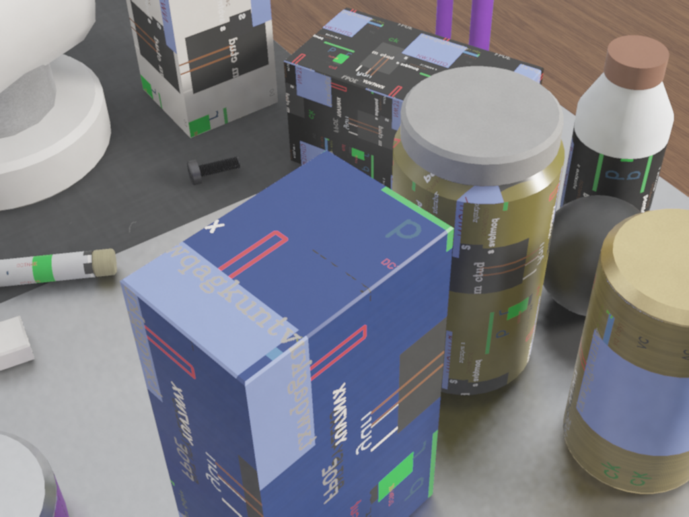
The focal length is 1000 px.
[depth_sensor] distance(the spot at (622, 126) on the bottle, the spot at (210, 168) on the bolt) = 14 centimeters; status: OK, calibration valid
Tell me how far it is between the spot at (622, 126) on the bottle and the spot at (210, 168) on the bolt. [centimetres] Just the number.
14
